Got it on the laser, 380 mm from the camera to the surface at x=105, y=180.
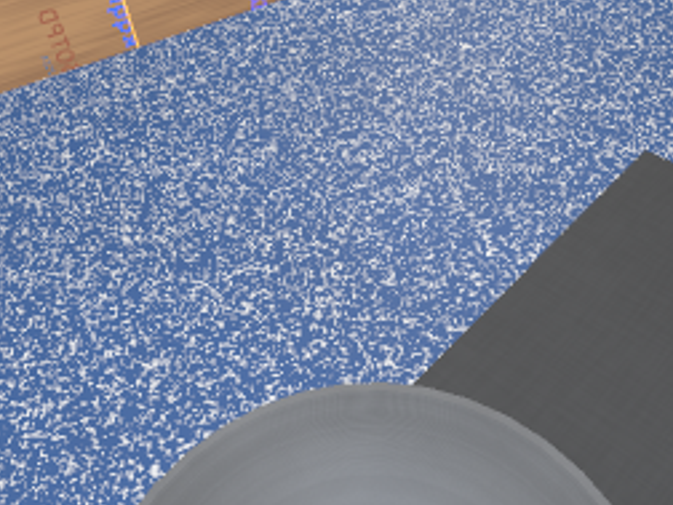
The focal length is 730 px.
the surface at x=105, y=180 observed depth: 380 mm.
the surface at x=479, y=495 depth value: 235 mm.
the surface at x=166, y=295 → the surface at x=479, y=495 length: 163 mm.
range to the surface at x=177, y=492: 226 mm.
